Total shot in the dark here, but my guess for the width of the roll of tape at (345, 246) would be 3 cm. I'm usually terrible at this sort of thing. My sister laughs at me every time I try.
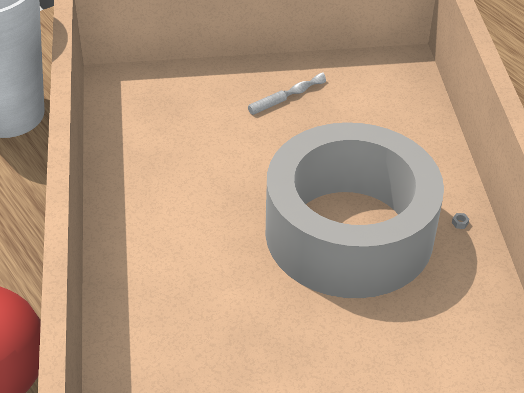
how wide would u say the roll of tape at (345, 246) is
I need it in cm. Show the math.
Depth ≈ 62.5 cm
Endpoints: (266, 206), (439, 214)
Span in the image = √((439 - 266)² + (214 - 206)²) = 173 px
Focal length ≈ 1020 px
Actual span = depth · span in the image / focal length = 62.5 · 173 / 1020 = 10.6 cm
